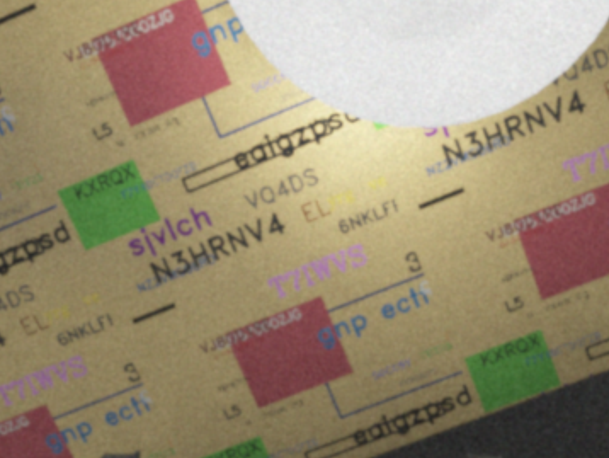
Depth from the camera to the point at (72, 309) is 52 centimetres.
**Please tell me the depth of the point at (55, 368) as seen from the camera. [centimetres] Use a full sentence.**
The camera sees the point at (55, 368) at a depth of 52.9 cm.

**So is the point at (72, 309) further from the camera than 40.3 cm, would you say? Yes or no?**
Yes

